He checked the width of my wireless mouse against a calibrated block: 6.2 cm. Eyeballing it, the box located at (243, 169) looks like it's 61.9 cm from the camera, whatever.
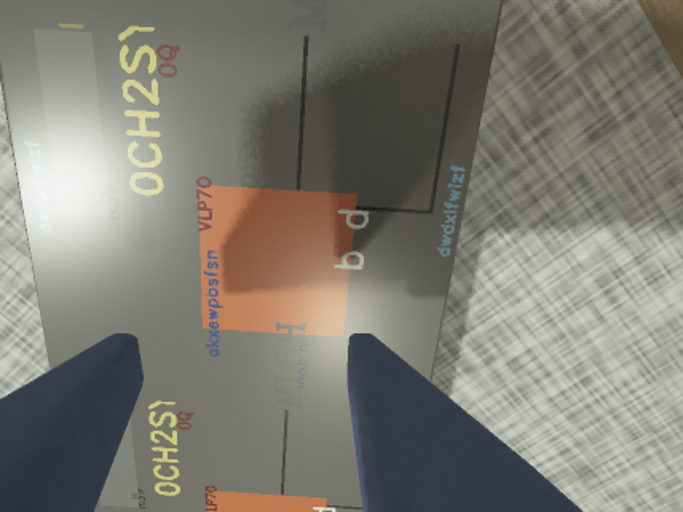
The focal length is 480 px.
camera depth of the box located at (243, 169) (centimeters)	9.8
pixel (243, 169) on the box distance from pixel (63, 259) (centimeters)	4.7
